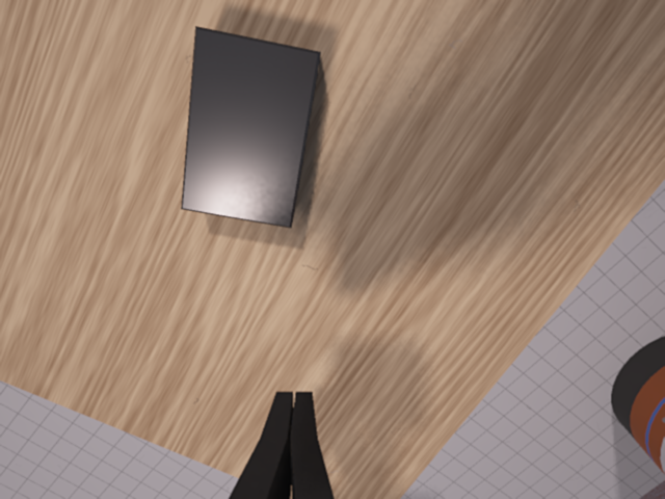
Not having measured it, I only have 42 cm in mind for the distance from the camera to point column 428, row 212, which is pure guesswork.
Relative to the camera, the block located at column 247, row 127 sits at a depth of 15 cm.
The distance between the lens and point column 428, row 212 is 19 cm.
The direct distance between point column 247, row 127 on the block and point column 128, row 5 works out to 6 cm.
